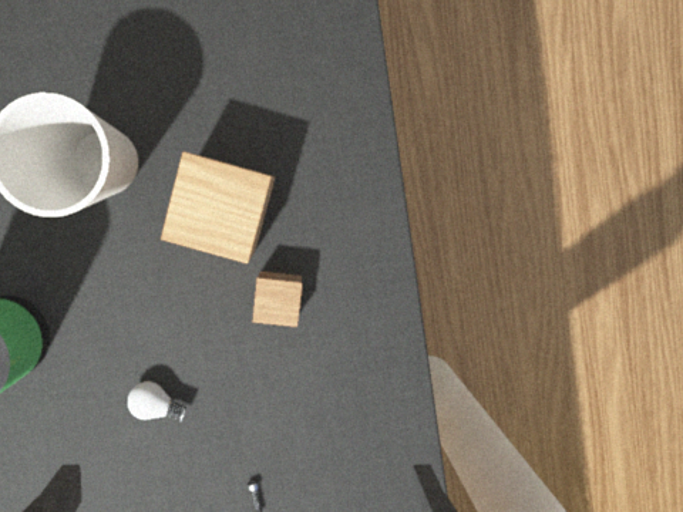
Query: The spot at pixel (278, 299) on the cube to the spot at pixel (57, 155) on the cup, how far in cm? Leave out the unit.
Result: 19
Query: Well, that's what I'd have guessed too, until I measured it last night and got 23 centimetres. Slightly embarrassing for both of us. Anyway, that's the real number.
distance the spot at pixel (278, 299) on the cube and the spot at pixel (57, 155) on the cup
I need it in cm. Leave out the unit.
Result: 23
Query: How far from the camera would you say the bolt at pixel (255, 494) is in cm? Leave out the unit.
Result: 58
